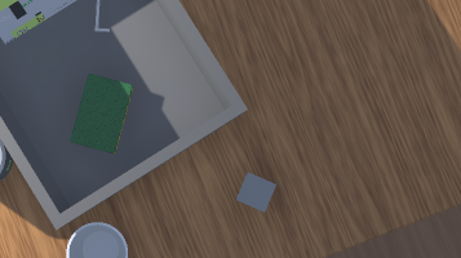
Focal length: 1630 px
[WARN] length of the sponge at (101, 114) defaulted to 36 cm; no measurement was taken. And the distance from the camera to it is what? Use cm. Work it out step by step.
Actual size: about 8.9 cm
Edge pixels: (92, 148), (111, 79)
Size in the image = sqrt((111 - 92)^2 + (148 - 79)^2) = 72 px
Depth = focal length * actual size / size in the image = 1630 * 8.9 / 72 = 201.5 cm
